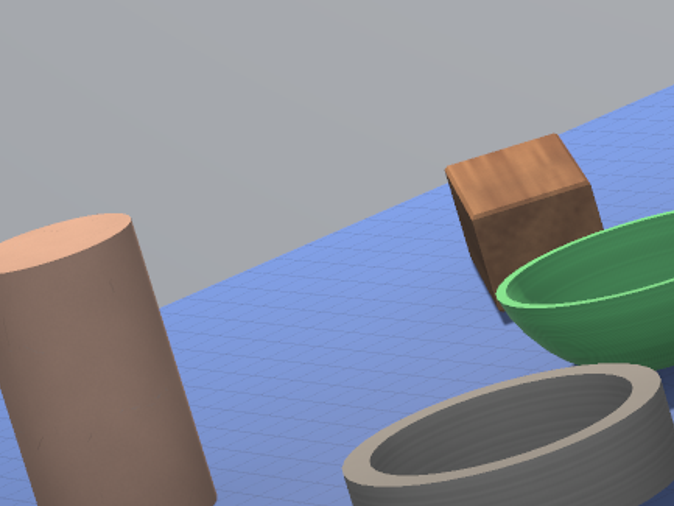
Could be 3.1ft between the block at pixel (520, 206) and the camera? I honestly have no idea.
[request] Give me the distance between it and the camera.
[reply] It's 6.3ft away.
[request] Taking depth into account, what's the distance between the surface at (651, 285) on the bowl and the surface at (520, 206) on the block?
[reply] The distance is about 0.5ft.
